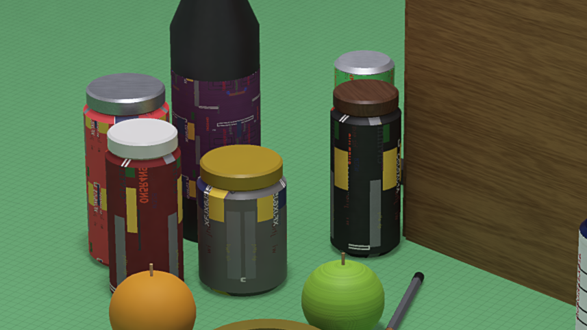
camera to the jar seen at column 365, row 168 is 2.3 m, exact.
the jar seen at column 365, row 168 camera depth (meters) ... 2.3
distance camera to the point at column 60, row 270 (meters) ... 2.3
